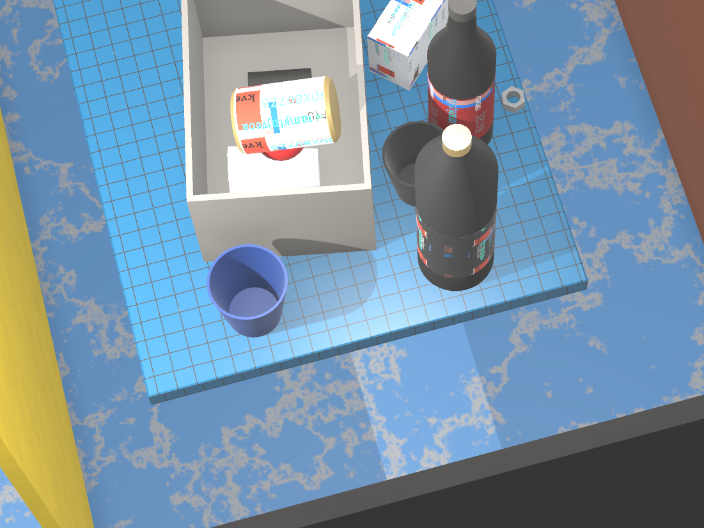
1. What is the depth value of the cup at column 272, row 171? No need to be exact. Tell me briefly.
Estimated at 2.3 m.
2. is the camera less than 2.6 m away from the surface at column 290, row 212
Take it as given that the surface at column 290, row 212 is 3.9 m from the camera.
no
